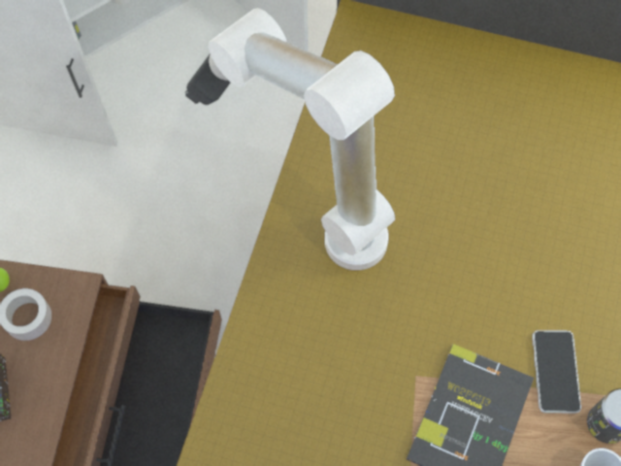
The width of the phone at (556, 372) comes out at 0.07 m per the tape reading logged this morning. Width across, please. 0.07 m
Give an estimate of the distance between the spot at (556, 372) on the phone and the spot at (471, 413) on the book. 0.17 m
